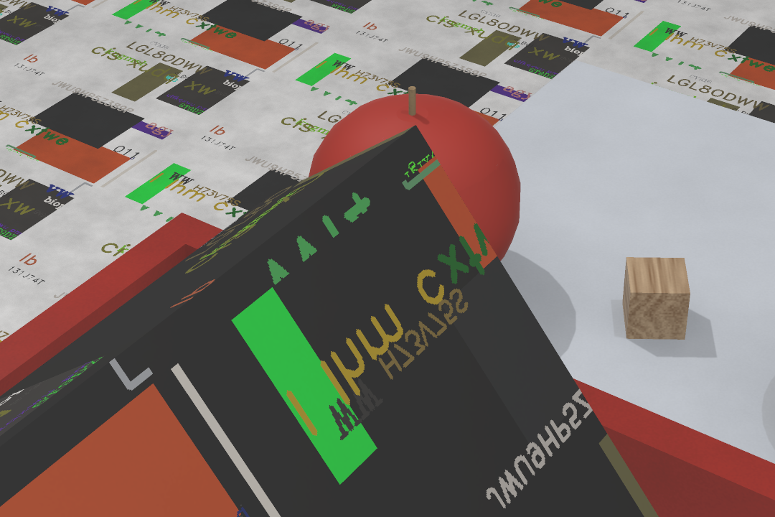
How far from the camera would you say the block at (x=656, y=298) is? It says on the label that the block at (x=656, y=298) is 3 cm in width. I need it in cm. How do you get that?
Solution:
Actual size ~ 3.0 cm (given)
Endpoints: (623, 297), (689, 298)
Apparent size = sqrt((689 - 623)**2 + (298 - 297)**2) = 66 px
Focal length ~ 1610 px
Depth = focal length * actual size / apparent size = 1610 * 3.0 / 66 = 73.2 cm
